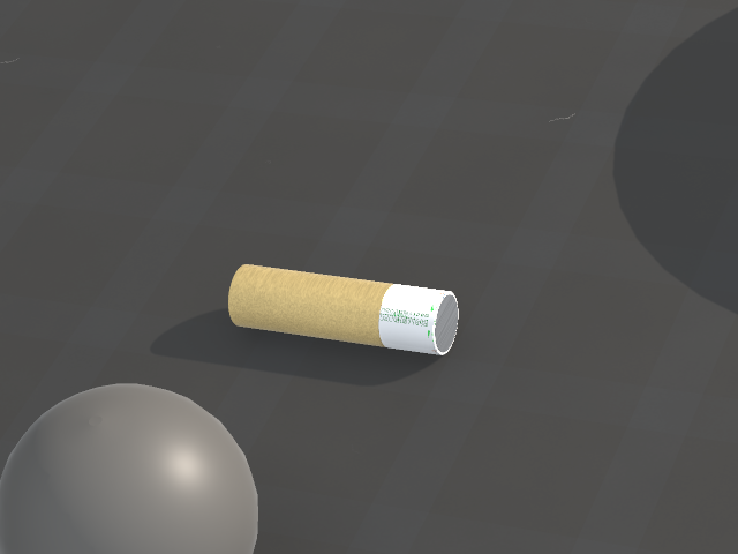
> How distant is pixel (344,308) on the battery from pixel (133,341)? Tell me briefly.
About 7 centimetres.
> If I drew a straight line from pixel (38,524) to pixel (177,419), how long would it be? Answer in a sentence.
They're about 4.3 centimetres apart.
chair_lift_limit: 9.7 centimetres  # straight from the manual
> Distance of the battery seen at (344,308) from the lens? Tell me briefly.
Close to 72.1 centimetres.
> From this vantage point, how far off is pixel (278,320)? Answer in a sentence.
It's roughly 73.1 centimetres from the lens.
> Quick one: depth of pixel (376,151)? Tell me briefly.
About 80.1 centimetres from the camera.
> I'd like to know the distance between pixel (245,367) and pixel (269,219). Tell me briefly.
approx 6.7 centimetres
